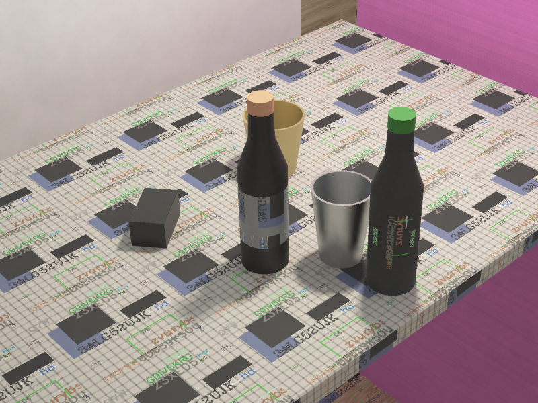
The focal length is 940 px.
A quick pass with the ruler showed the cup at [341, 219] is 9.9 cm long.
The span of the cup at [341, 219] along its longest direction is 9.9 cm.
